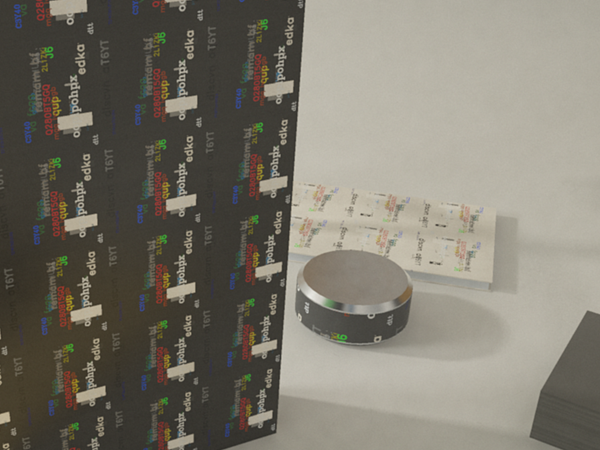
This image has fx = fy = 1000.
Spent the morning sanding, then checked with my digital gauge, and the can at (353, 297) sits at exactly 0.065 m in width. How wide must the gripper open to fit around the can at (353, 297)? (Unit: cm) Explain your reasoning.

Physical size = 6.5 cm (your figure)
There's nothing to calculate: the width is 6.5 cm.
